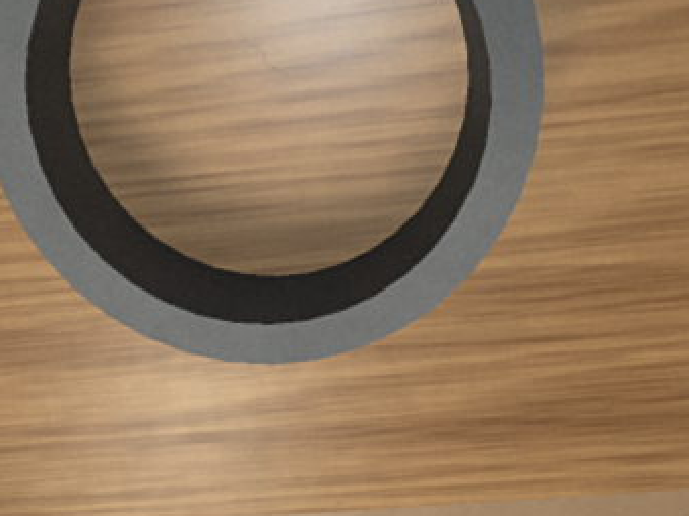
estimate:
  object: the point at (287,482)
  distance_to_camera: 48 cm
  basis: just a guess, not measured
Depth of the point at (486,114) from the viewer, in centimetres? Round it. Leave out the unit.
13
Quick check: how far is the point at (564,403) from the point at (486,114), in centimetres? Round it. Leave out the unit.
8
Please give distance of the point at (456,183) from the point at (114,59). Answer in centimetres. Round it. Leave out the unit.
7
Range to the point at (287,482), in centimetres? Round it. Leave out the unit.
18
